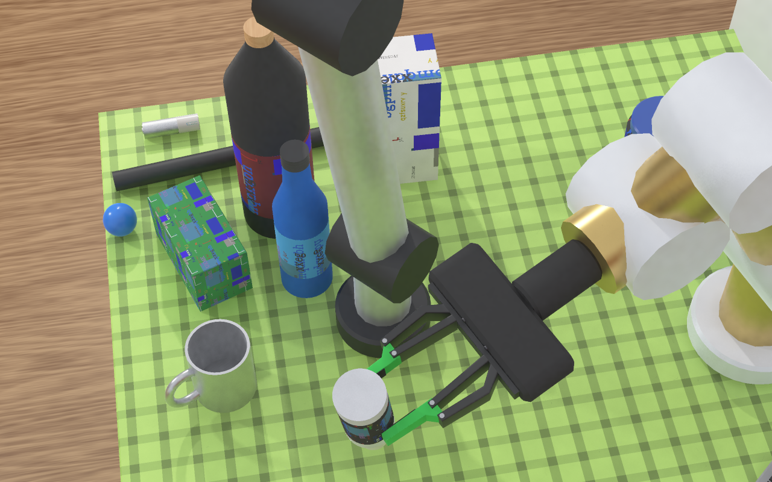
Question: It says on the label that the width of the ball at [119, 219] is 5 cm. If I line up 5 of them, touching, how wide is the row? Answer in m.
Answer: 0.25

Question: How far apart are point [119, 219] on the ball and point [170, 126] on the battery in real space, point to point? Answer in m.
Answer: 0.21

